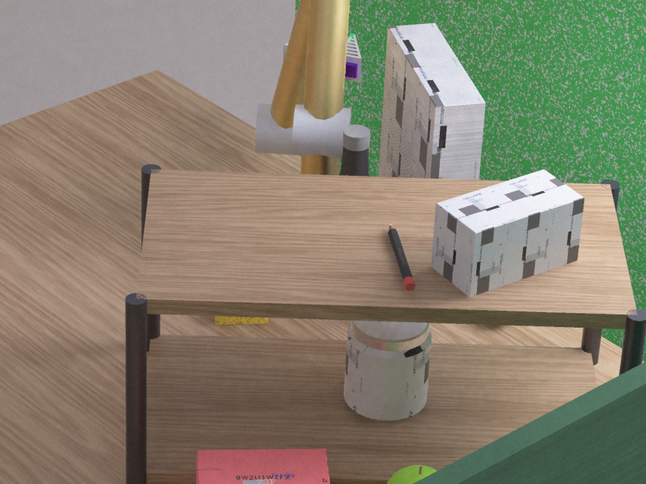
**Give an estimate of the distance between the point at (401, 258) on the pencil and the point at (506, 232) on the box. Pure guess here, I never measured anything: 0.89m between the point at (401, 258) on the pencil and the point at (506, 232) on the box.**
0.12m

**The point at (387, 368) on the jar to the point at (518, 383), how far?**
0.19m

